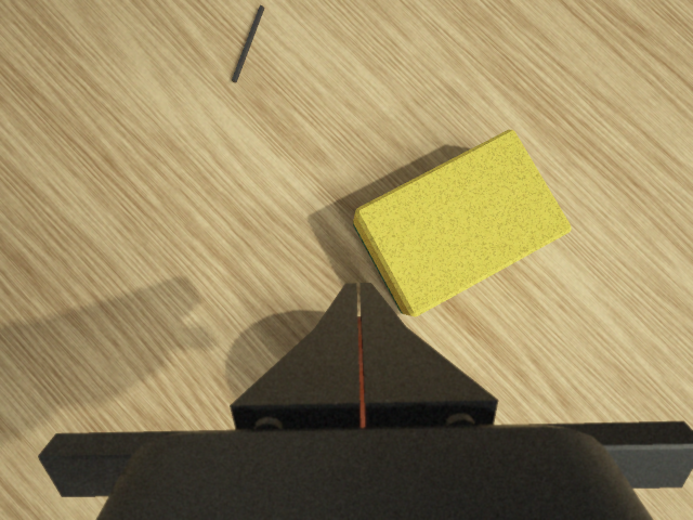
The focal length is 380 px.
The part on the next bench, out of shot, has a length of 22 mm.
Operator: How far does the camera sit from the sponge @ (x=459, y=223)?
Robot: Maybe 199 mm.
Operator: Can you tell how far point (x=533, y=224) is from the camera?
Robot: It's roughly 200 mm from the lens.
